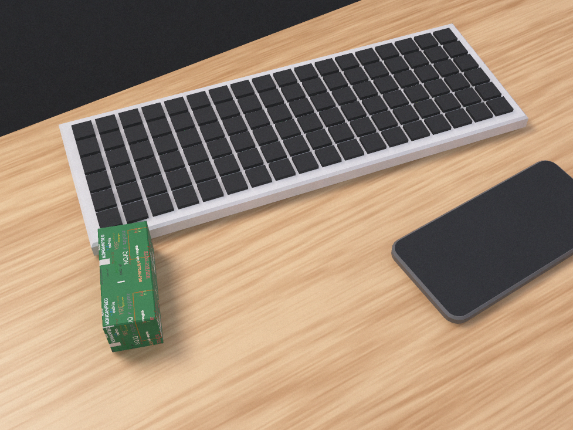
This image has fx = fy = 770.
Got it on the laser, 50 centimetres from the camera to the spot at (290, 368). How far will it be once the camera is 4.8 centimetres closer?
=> 45.2 centimetres
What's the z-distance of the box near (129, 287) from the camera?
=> 50 centimetres
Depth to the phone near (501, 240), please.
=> 55 centimetres
